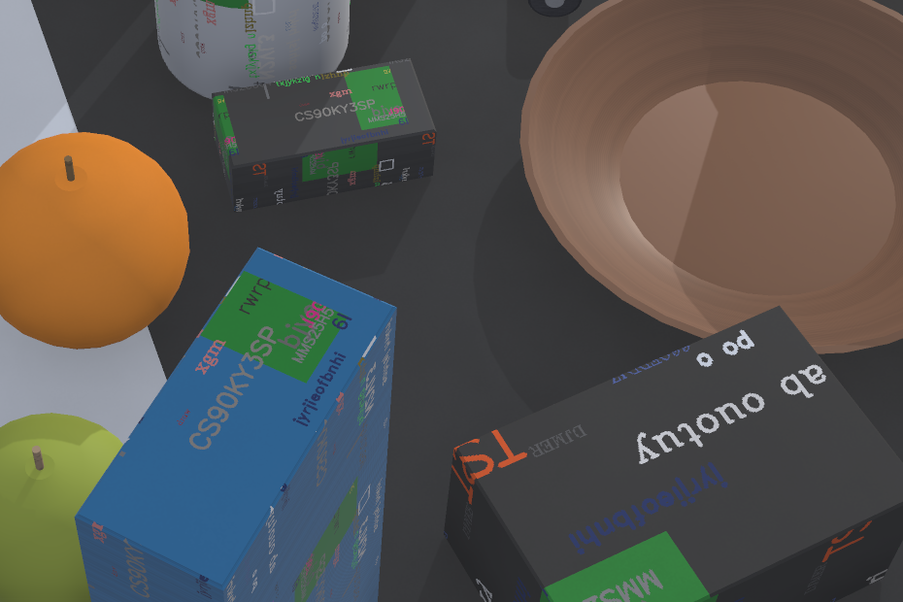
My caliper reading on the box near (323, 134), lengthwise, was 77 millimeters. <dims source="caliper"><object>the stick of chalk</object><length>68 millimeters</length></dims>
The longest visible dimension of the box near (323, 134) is 77 millimeters.
